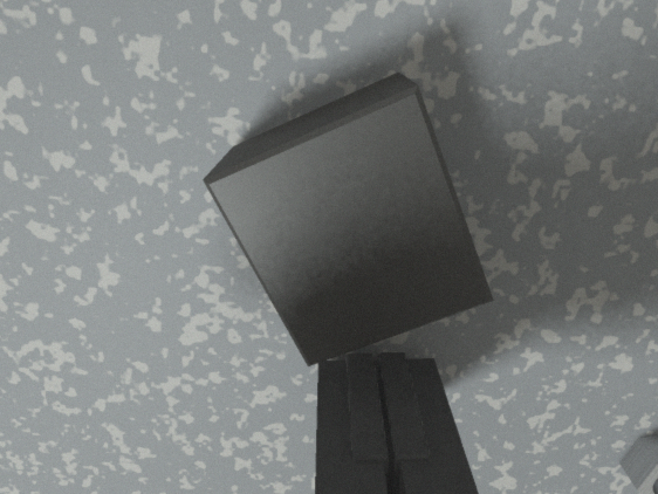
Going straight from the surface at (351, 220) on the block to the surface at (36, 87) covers 2.6 inches.
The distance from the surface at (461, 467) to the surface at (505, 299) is 1.6 inches.
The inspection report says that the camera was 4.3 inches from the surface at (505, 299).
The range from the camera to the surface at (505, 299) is 4.3 inches.
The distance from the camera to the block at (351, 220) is 3 inches.
